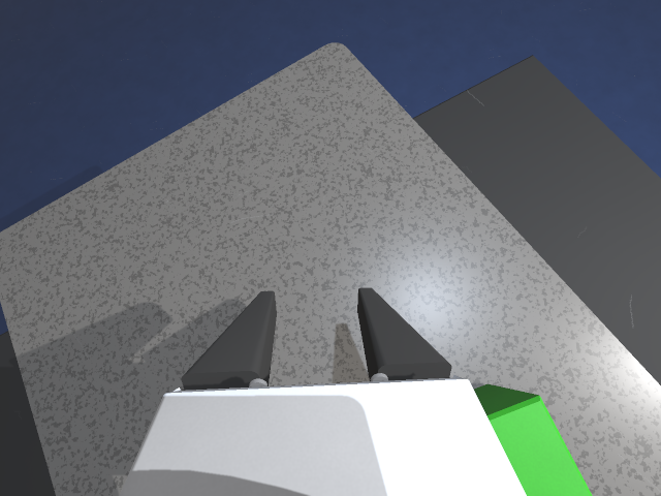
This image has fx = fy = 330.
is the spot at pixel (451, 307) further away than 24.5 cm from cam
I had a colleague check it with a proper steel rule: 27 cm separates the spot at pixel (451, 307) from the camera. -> yes
